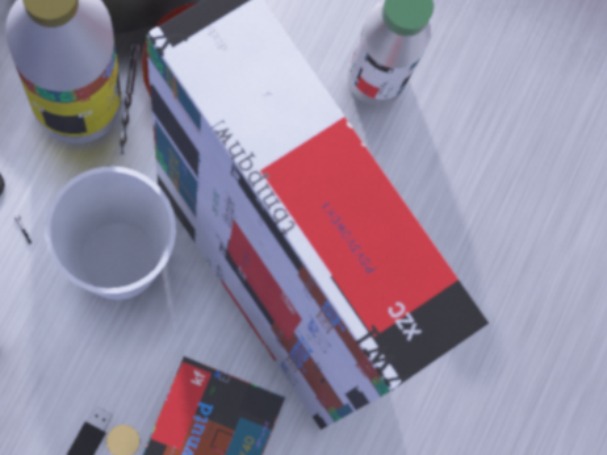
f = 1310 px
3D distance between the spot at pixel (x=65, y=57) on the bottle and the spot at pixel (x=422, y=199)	28cm
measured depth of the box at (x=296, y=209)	58.7cm
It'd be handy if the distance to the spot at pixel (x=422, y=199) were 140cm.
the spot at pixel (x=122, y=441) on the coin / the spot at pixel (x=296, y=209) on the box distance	32.1cm
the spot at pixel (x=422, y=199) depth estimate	90.4cm
